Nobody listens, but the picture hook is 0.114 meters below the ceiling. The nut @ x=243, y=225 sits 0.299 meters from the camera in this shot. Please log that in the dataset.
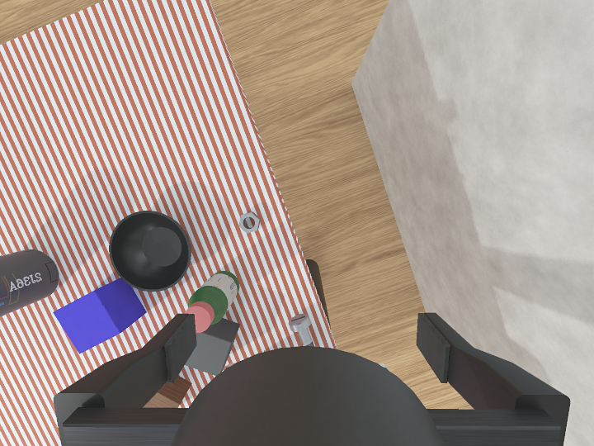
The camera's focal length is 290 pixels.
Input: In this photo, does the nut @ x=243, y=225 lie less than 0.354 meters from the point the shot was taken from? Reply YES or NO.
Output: YES
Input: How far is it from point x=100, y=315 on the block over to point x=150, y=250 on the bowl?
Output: 0.074 meters
